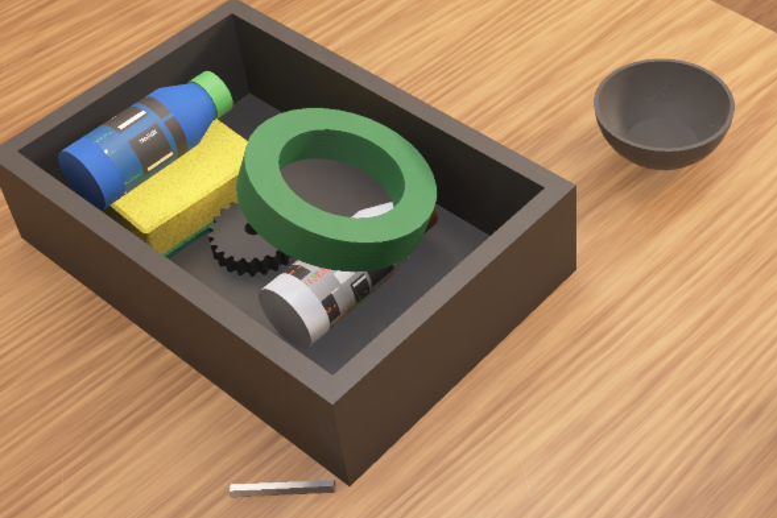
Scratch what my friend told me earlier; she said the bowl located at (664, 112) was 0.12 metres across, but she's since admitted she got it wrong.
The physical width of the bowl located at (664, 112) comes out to 0.092 metres.
